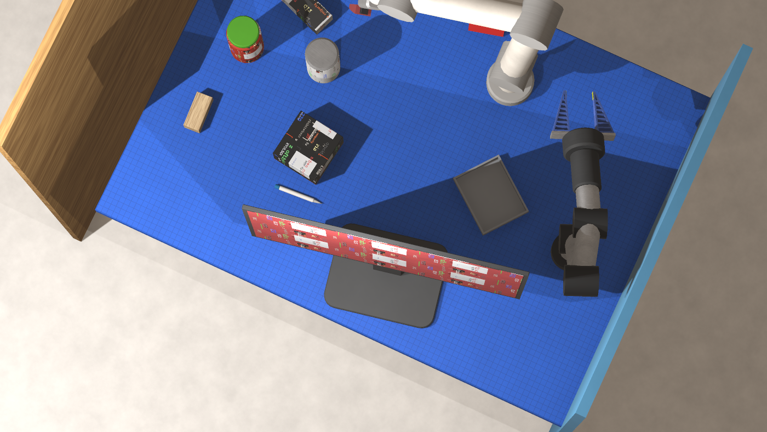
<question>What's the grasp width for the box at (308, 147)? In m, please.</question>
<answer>0.1 metres.</answer>
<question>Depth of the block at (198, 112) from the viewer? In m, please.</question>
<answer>4.86 metres.</answer>
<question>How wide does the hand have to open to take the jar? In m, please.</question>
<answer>0.07 metres.</answer>
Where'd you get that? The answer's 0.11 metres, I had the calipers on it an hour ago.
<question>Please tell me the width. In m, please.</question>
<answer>0.11 metres.</answer>
